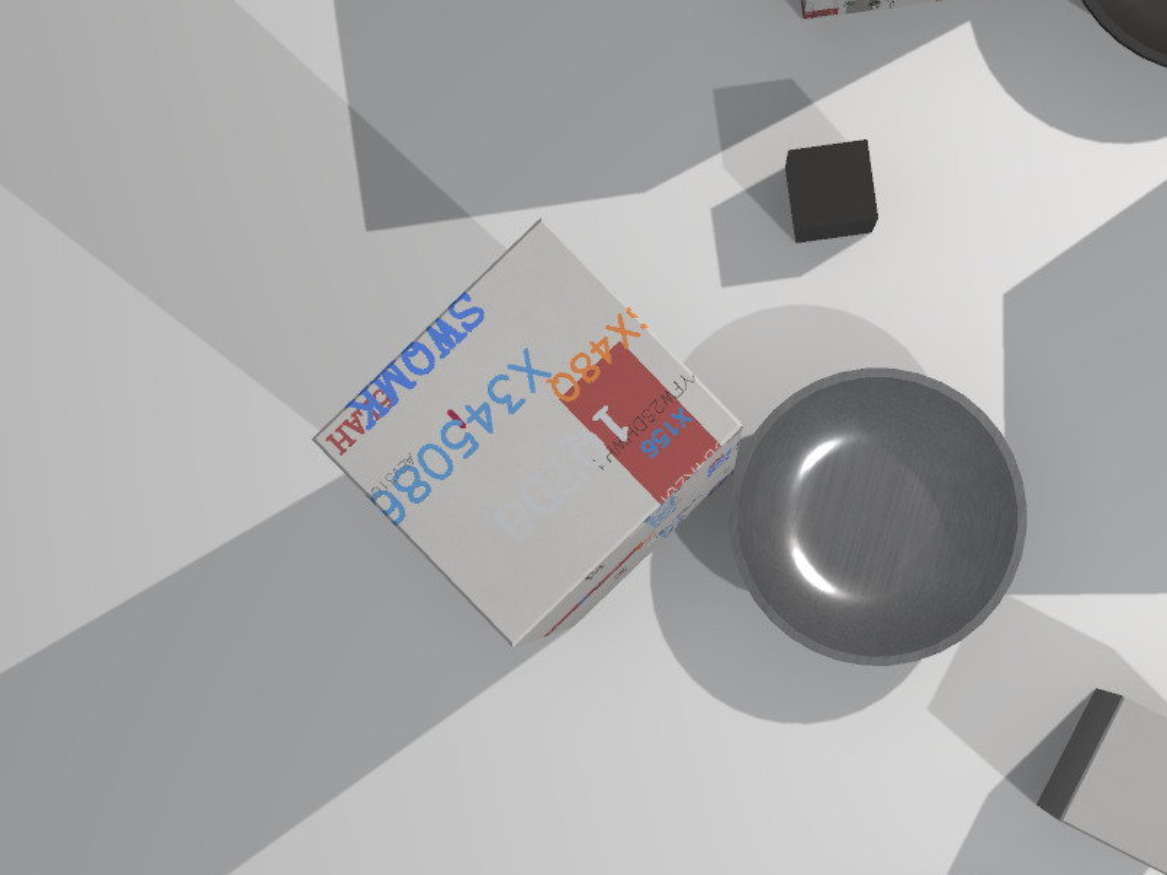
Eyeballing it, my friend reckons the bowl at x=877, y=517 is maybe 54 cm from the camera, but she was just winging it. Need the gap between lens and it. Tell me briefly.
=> The bowl at x=877, y=517 is at a depth of 63.6 cm.
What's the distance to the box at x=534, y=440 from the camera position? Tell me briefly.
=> Along the camera's viewing axis, the box at x=534, y=440 is 44.2 cm out.
